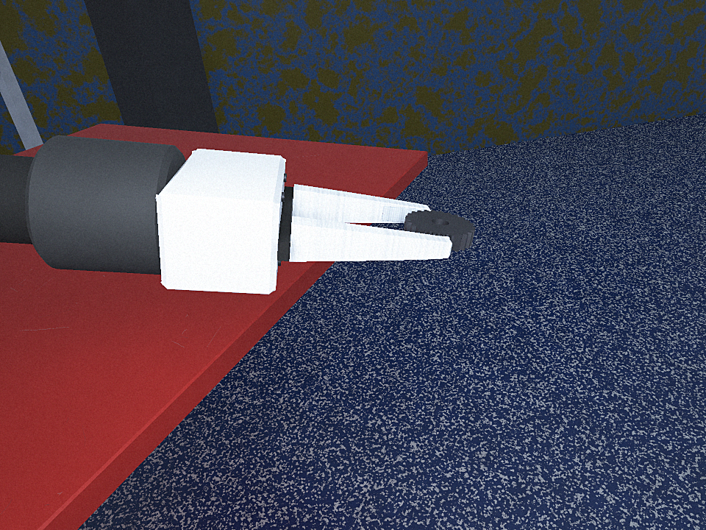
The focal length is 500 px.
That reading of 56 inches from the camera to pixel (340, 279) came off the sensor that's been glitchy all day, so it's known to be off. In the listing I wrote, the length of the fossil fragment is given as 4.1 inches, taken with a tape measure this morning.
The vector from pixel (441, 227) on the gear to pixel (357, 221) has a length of 2 inches.
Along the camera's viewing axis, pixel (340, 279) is 76 inches out.
